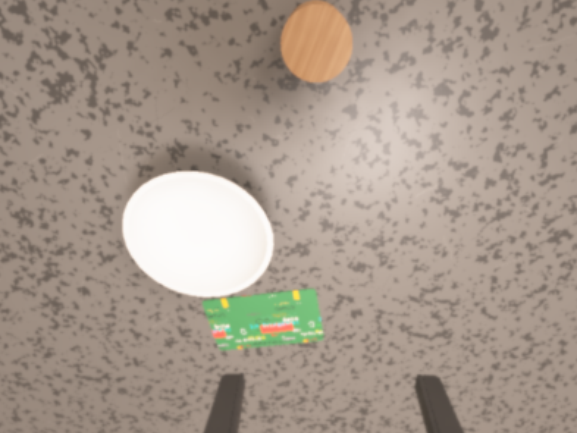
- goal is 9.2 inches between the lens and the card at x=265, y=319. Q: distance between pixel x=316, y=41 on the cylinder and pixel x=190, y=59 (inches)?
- roughly 3 inches
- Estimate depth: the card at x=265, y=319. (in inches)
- roughly 12.3 inches
